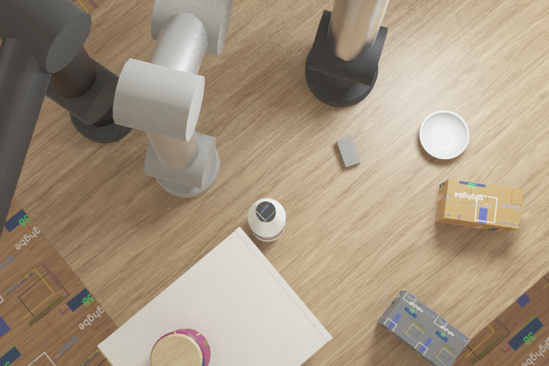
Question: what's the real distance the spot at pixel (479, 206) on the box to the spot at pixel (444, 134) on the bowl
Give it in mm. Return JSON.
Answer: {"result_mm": 158}

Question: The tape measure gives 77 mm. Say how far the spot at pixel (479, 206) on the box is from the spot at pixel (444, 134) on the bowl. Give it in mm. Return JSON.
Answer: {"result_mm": 77}

